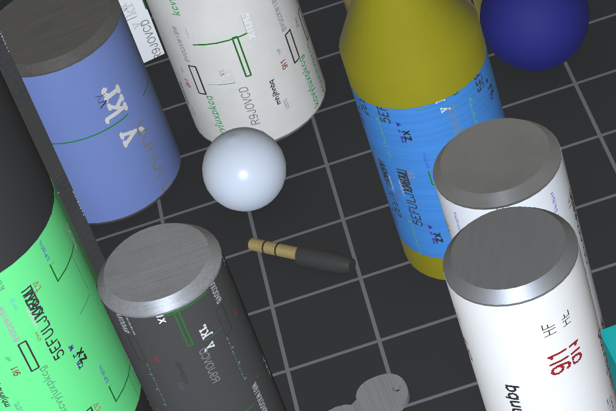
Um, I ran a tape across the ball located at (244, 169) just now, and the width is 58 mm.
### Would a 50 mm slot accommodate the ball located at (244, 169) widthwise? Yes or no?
No

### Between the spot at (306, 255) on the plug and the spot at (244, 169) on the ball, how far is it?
77 mm

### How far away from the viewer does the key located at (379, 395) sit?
1271 mm

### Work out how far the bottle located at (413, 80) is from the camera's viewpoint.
1224 mm

